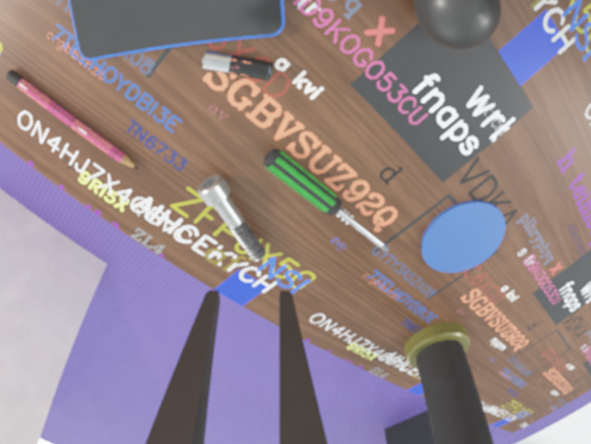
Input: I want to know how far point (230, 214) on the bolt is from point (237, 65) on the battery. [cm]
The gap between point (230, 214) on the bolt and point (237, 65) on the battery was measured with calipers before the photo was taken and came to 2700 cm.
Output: 2700 cm can't be right. It looks like about 12.9 cm.
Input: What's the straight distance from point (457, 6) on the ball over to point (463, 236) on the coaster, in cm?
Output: 24.4 cm.
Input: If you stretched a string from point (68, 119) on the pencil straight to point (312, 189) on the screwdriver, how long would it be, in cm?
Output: 21.6 cm.
